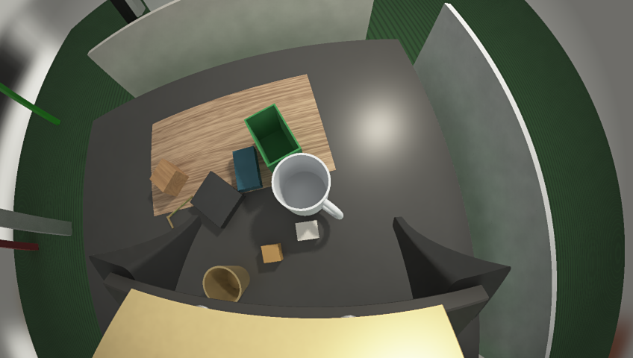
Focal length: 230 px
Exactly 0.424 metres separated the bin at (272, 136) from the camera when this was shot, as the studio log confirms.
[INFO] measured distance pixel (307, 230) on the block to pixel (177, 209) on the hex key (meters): 0.267
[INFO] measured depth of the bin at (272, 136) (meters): 0.424
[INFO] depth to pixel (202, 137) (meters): 0.43
